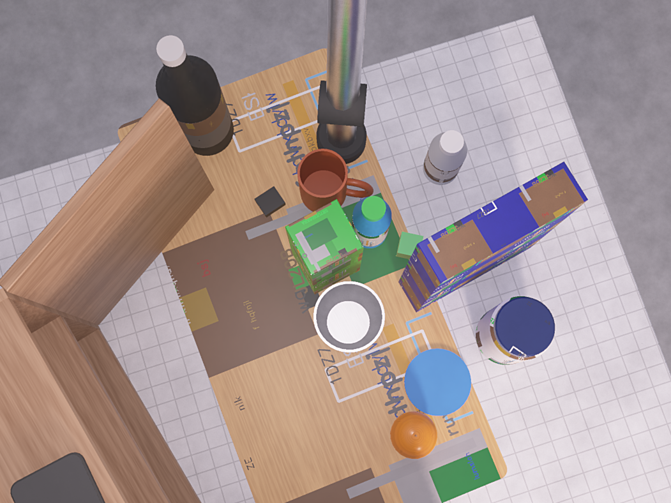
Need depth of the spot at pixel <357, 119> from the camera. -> 113.3 centimetres from the camera.
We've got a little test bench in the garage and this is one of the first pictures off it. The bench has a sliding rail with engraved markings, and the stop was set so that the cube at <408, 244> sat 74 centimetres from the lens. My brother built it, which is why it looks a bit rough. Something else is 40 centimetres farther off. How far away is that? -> That would be 114 centimetres.
